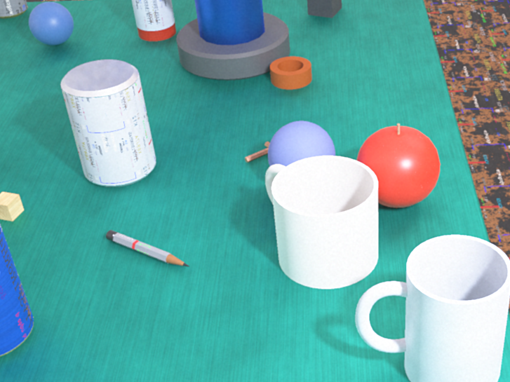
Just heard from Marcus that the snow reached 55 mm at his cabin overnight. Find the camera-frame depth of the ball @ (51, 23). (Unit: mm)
1063
